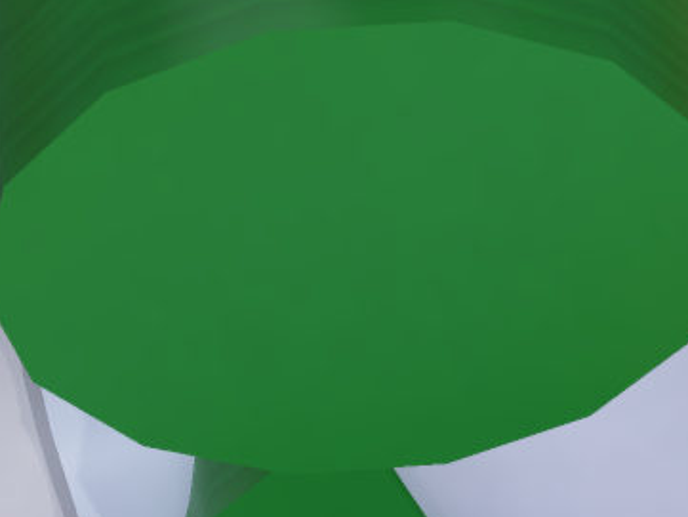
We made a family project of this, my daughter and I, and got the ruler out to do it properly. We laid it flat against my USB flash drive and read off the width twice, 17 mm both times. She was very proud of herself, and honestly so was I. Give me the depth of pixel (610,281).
I'd say 518 mm.
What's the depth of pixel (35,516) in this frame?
Its depth is about 633 mm.
